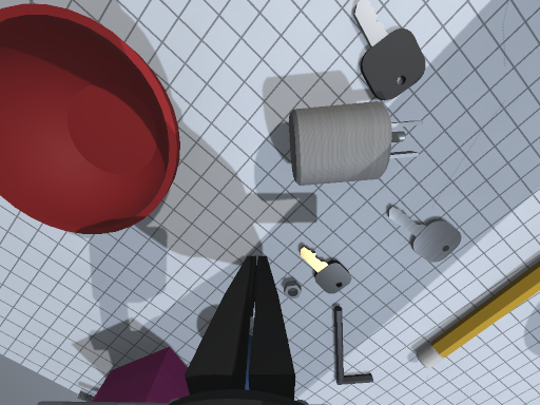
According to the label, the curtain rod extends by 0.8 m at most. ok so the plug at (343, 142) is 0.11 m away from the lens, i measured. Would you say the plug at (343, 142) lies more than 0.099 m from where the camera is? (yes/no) Yes.
